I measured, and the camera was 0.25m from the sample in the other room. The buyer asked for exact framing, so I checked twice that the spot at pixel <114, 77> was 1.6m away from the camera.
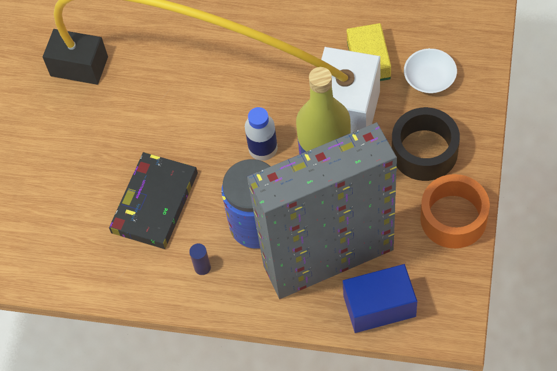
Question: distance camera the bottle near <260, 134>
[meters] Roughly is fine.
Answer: about 1.5m

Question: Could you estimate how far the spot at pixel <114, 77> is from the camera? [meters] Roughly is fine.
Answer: 1.6m

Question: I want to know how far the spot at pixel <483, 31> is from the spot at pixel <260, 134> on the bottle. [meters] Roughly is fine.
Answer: about 0.3m

